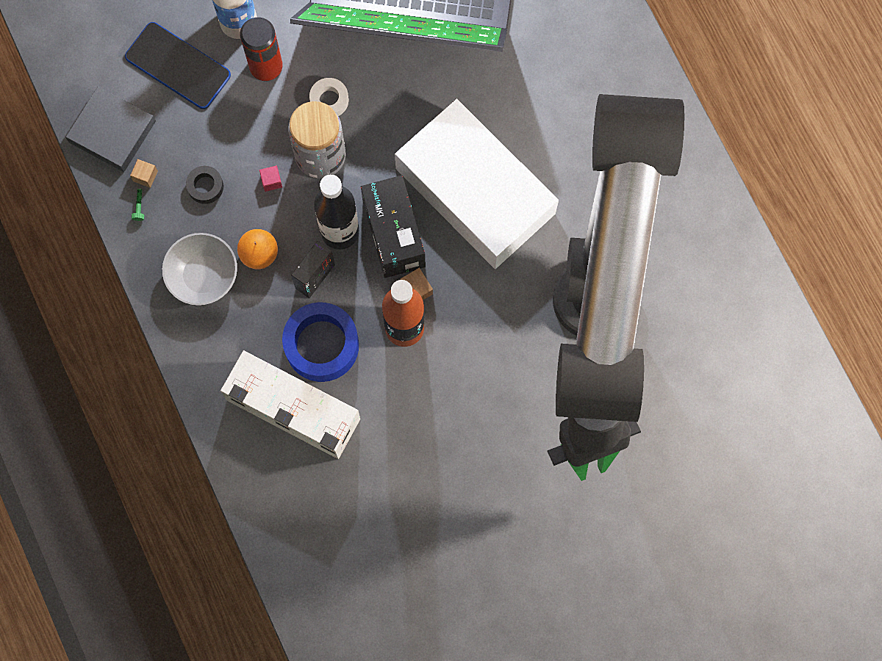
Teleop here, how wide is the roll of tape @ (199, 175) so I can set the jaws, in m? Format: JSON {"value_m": 0.05}
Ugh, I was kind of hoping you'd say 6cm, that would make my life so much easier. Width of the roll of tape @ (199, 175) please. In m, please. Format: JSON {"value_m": 0.05}
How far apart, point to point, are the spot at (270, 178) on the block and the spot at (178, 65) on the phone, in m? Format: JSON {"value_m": 0.25}
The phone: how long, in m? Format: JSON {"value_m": 0.16}
